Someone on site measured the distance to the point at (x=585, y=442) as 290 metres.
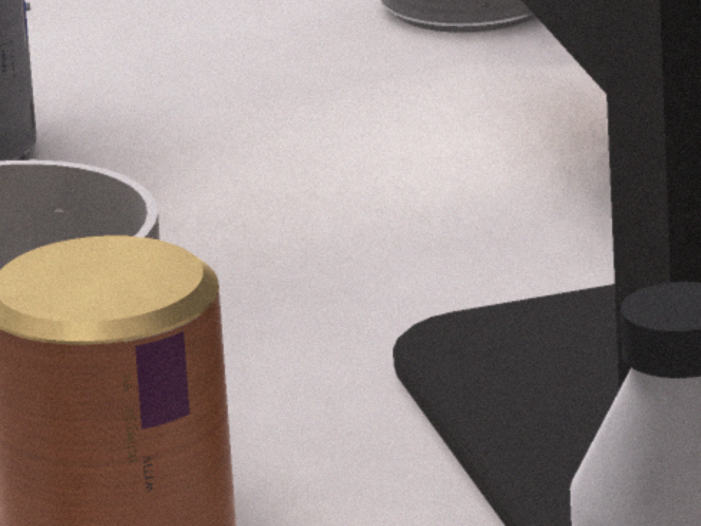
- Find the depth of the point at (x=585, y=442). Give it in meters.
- That 290 metres doesn't fit this picture. I'd estimate 1.78 metres.
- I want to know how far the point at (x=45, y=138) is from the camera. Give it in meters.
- The depth is 2.05 metres.
